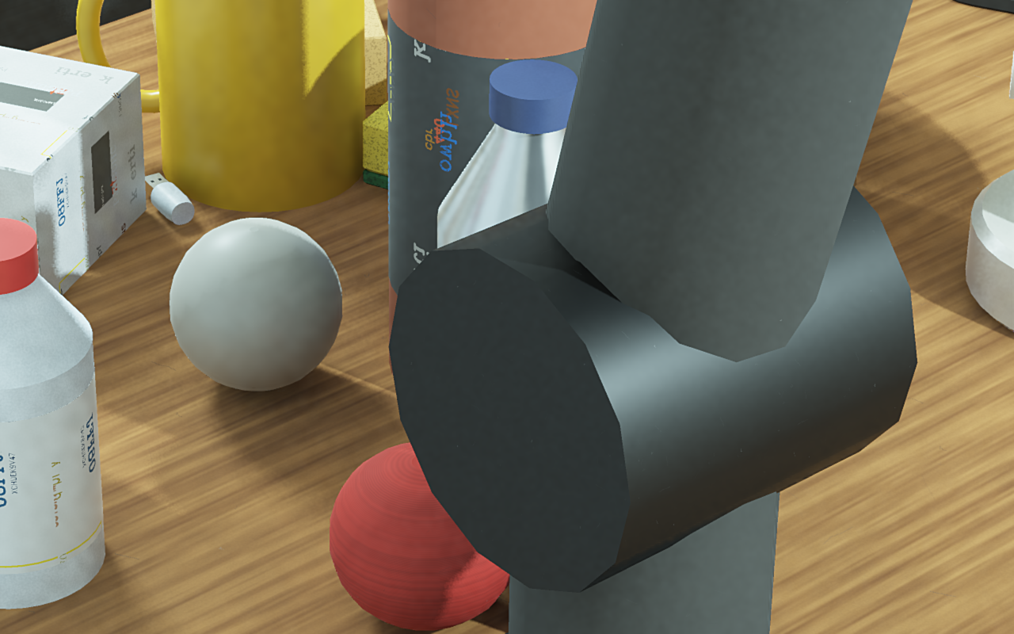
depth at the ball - 1.22 m.
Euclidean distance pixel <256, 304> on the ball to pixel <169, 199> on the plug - 0.16 m.
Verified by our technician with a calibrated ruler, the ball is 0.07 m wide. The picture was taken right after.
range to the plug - 1.46 m.
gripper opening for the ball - 0.07 m.
